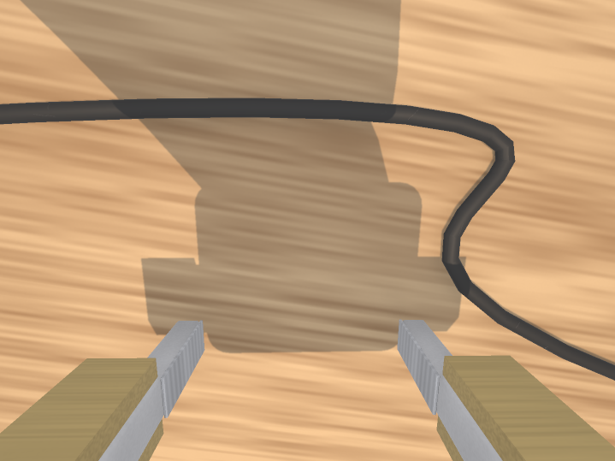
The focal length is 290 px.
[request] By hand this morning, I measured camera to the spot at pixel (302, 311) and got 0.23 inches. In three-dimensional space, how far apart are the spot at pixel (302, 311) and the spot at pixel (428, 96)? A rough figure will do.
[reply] About 4 inches
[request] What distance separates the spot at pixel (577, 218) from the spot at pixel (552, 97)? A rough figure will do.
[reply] About 2 inches
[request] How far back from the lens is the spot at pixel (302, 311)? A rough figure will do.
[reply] Roughly 5 inches. The 0.23 inches figure must have the wrong number or unit.
